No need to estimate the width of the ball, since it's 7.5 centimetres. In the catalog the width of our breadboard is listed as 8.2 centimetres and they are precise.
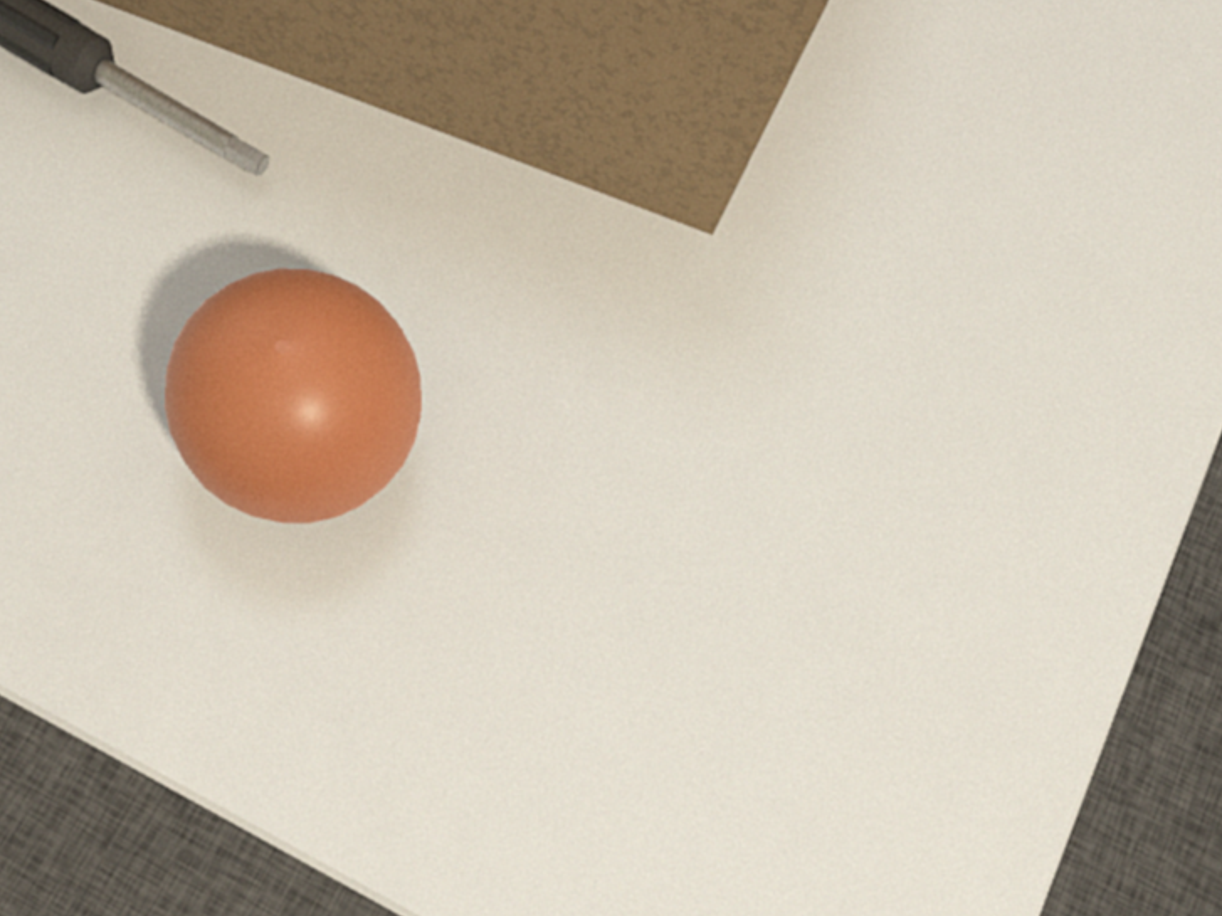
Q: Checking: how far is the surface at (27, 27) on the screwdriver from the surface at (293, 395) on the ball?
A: 19.5 centimetres
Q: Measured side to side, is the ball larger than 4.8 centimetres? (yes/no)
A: Yes
